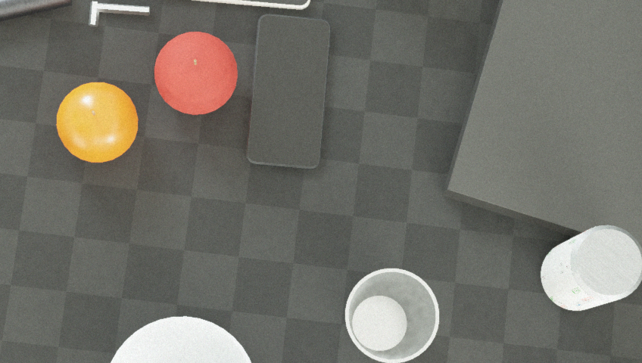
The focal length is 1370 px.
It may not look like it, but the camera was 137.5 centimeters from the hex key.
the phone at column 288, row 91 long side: 15.5 centimeters.
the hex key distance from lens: 137.5 centimeters.
